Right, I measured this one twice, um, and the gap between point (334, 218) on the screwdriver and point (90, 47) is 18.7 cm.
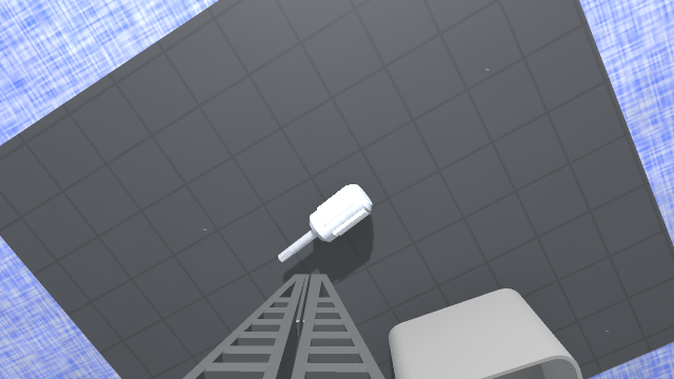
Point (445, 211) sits 26.8 cm from the camera.
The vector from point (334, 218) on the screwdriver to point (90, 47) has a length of 18.7 cm.
